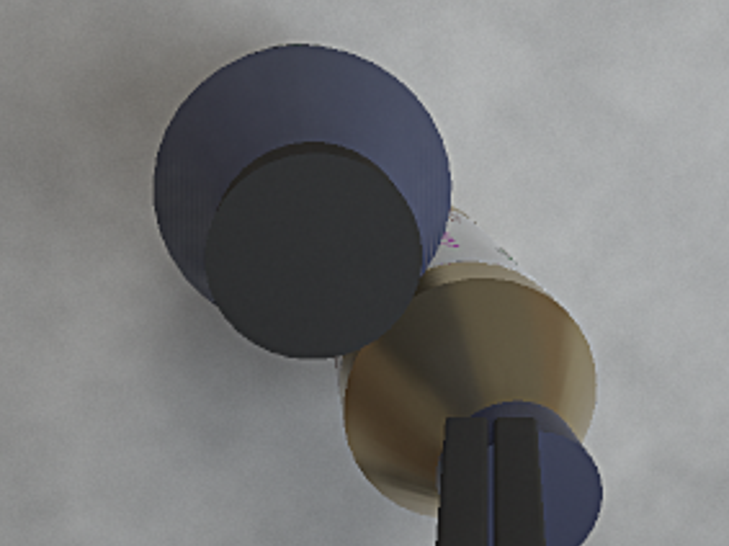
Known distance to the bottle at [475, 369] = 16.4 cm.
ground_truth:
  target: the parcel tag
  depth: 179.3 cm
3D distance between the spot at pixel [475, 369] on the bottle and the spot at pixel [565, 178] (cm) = 13.6
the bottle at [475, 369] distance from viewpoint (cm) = 16.4
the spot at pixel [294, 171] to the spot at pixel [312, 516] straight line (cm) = 22.5
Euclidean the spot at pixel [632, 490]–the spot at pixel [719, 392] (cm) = 5.4
